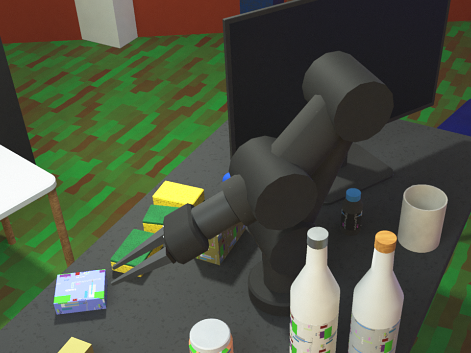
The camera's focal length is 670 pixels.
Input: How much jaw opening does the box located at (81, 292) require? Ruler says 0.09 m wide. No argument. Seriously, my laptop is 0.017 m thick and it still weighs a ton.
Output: Based on your figure, 0.09 m.
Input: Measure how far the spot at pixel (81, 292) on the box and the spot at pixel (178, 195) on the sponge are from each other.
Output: Straight line: 0.31 m.
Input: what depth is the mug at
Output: It's 1.26 m away.
